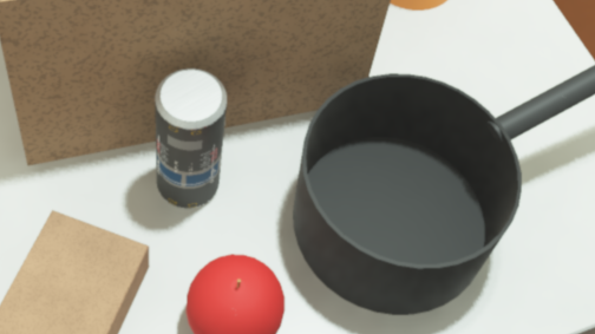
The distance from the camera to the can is 29.4 inches.
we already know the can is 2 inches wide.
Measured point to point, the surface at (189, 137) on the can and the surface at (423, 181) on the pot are 9.4 inches apart.
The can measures 2 inches across.
